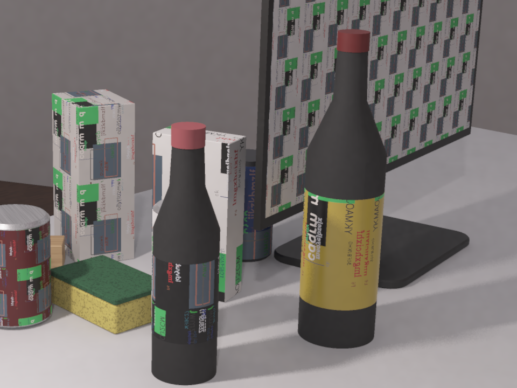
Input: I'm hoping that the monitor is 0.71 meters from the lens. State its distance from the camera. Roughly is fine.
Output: Depth: 1.33 meters.
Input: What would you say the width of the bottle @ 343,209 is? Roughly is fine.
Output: The bottle @ 343,209: about 0.07 meters.
